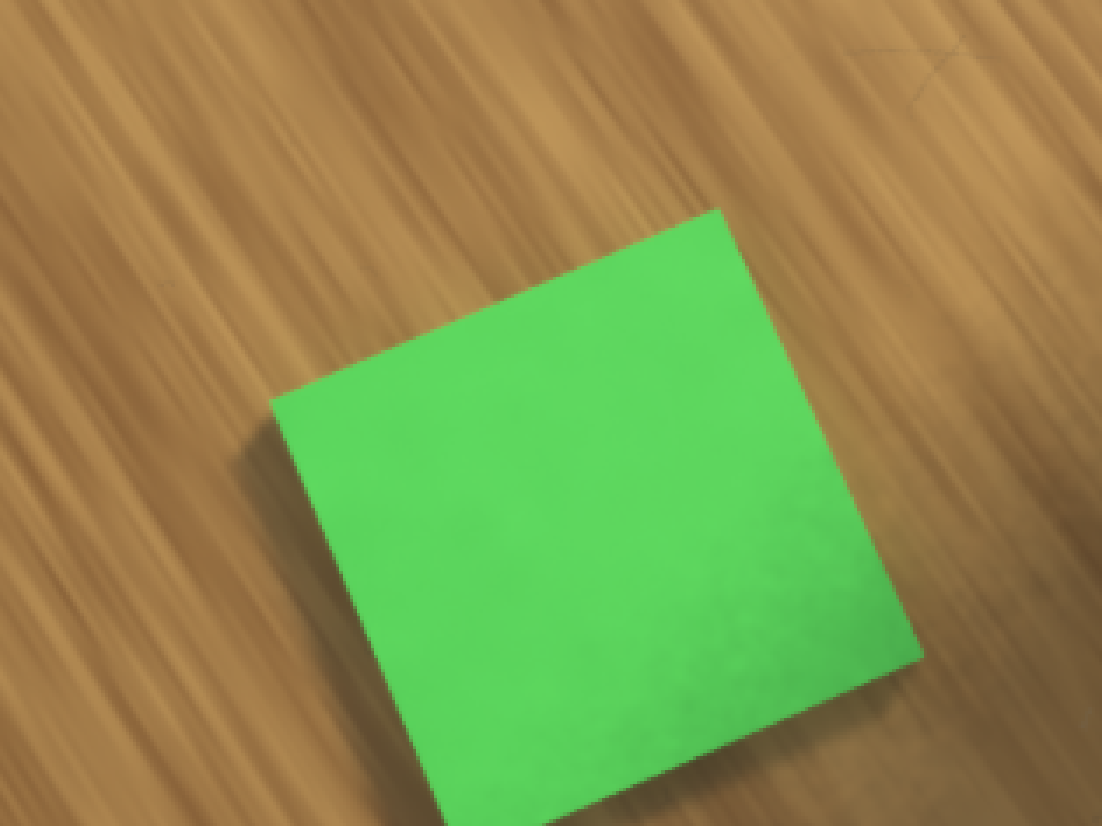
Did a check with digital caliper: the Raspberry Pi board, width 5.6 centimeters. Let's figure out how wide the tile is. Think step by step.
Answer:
Depth ≈ 25.2 cm
Endpoints: (366, 629), (819, 435)
Apparent size = √((819 - 366)² + (629 - 435)²) = 493 px
Focal length ≈ 2030 px
Actual size = depth · apparent size / focal length = 25.2 · 493 / 2030 = 6.1 cm
